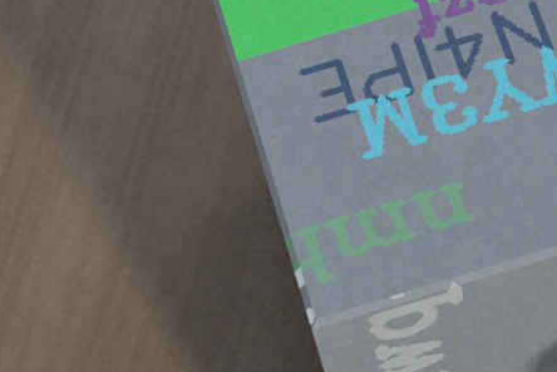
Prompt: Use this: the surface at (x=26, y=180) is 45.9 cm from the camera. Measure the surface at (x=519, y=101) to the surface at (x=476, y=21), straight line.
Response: 1.1 cm

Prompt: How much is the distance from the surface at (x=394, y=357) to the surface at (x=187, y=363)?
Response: 20.8 cm

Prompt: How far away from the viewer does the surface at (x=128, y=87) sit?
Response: 46.7 cm

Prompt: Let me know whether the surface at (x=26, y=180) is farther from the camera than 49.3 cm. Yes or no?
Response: no

